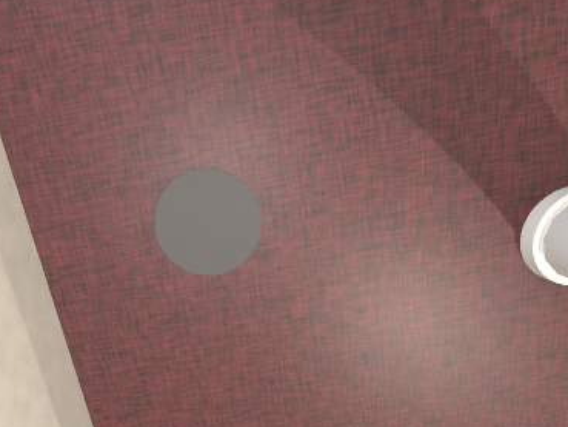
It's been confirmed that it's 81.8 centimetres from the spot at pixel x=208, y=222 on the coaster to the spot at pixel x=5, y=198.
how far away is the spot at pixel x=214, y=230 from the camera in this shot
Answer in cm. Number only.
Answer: 38.8
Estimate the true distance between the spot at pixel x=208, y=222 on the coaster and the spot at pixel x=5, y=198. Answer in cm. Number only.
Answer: 81.8
